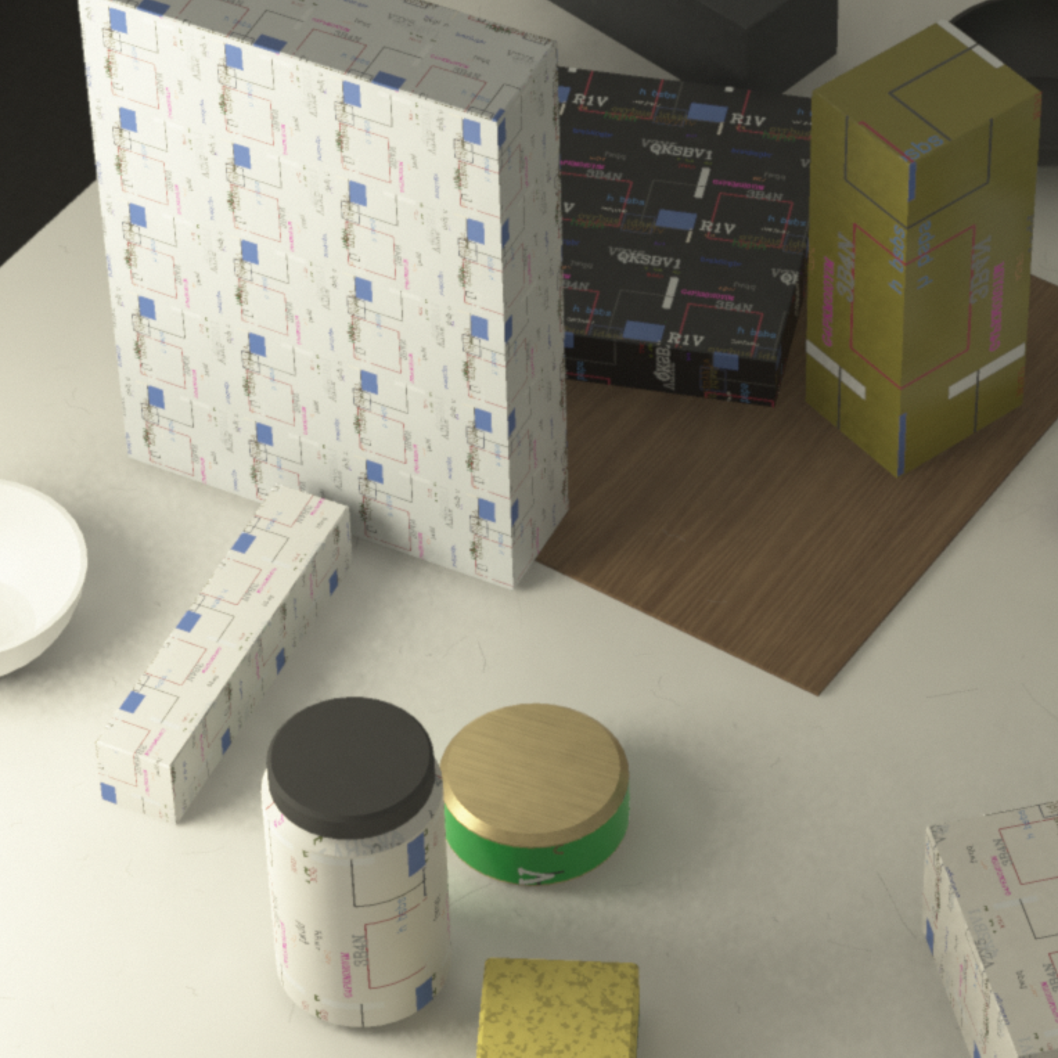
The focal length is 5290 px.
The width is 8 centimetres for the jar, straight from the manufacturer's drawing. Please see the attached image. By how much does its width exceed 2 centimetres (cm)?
6 centimetres
